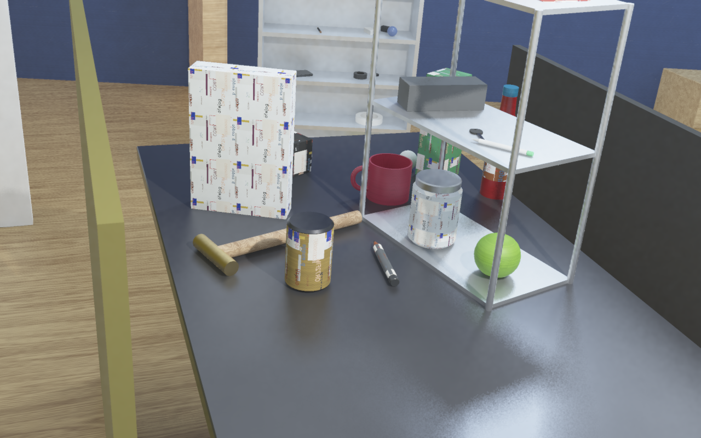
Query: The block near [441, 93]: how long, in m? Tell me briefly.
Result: close to 0.15m
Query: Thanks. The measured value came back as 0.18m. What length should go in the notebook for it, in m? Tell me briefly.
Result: 0.18m, going by the figure you gave.
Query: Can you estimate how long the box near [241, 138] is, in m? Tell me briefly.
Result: It's 0.32m long.
